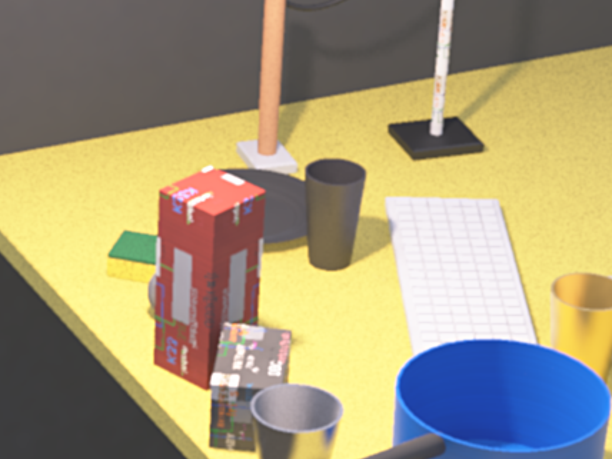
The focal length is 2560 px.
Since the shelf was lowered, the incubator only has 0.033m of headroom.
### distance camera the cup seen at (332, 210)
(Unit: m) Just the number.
2.73

